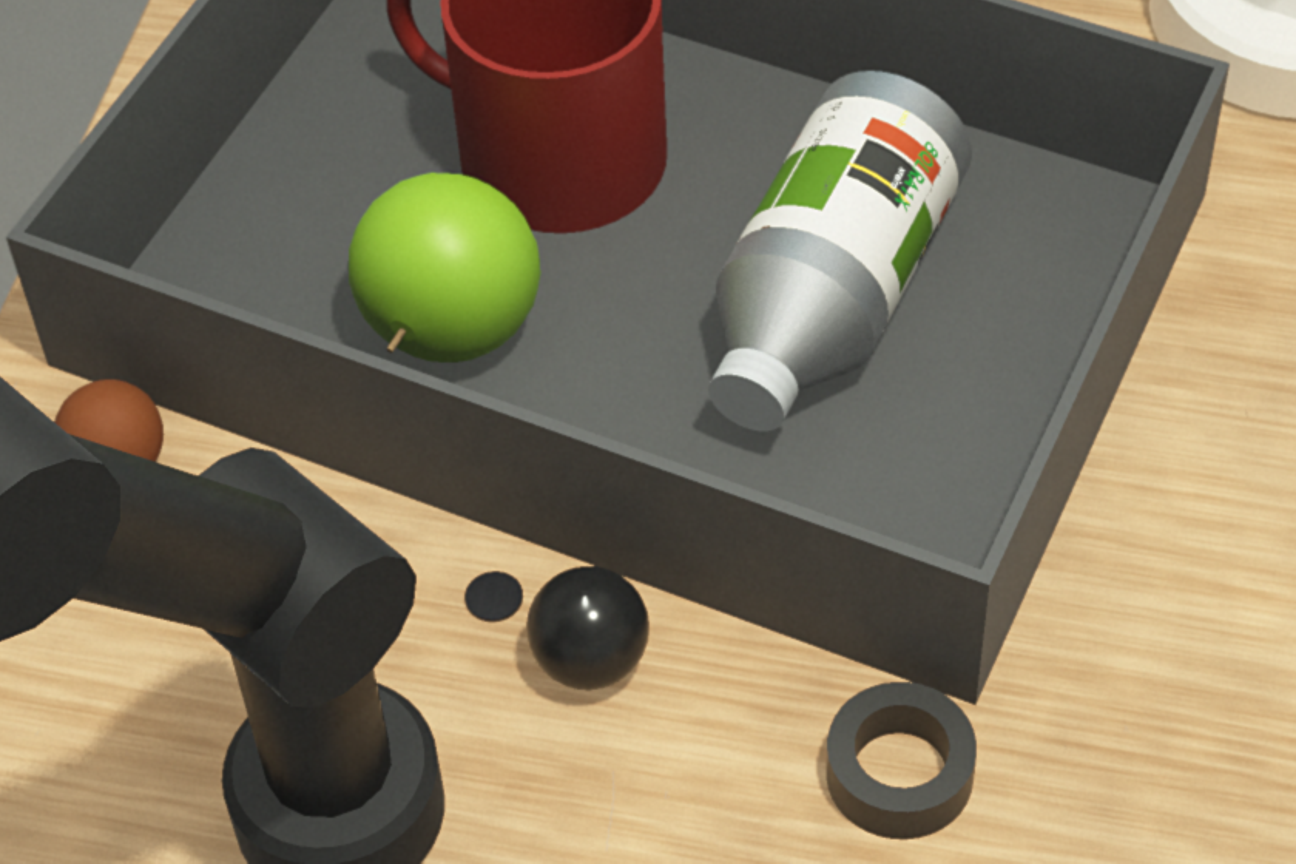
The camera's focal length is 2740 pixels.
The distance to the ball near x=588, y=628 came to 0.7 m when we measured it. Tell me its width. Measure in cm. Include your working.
Depth ~ 70.0 cm (given)
Edge pixels: (526, 627), (648, 627)
Span in the image = 648 - 526 = 122 px
True span = depth * span in the image / focal length = 70.0 * 122 / 2740 = 3.1 cm
